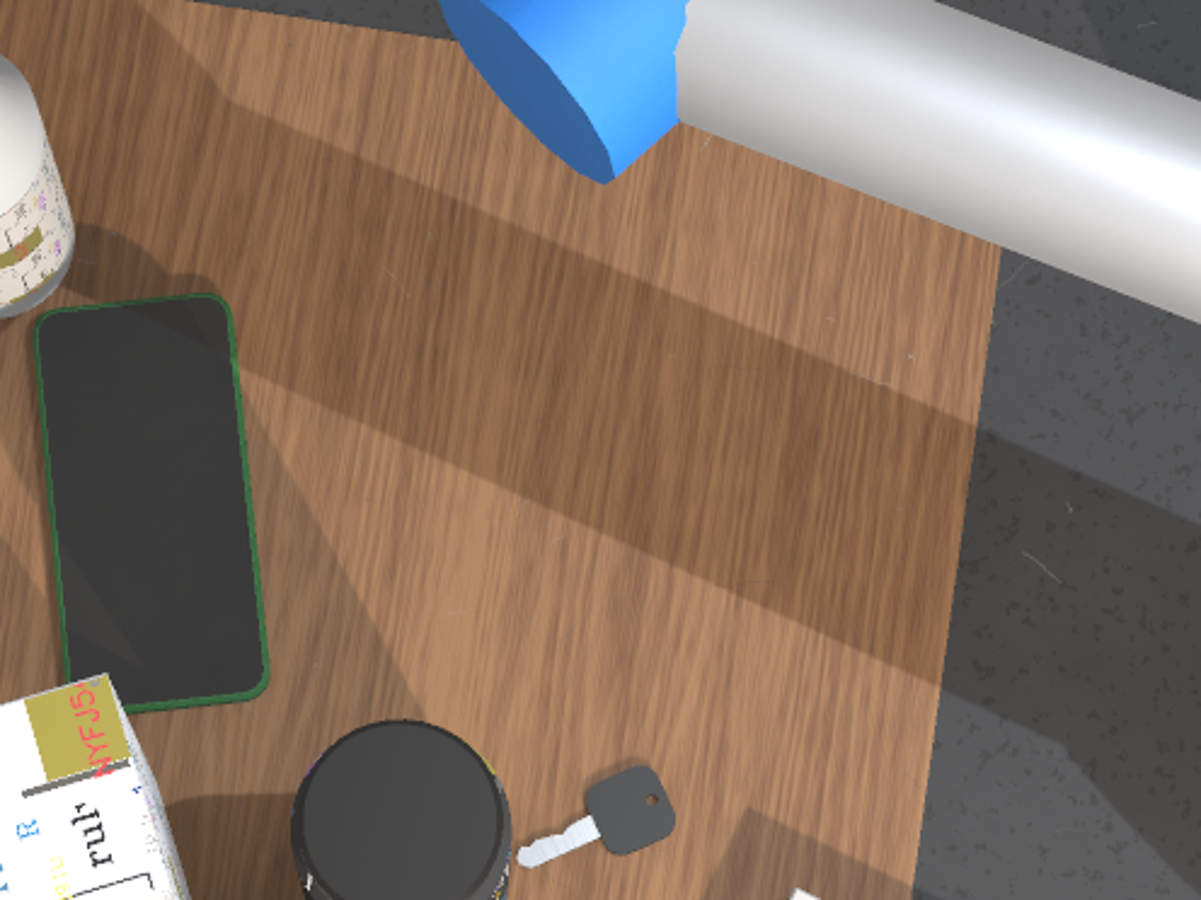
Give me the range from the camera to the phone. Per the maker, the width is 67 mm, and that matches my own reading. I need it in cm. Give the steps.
Real size ≈ 6.7 cm, as given
Opposite edges: (50, 515), (250, 494)
Size in pixels = √((250 − 50)² + (515 − 494)²) = 201 px
Focal length ≈ 4230 px
Depth = focal length × real size ÷ size in pixels = 4230 × 6.7 ÷ 201 = 141.0 cm
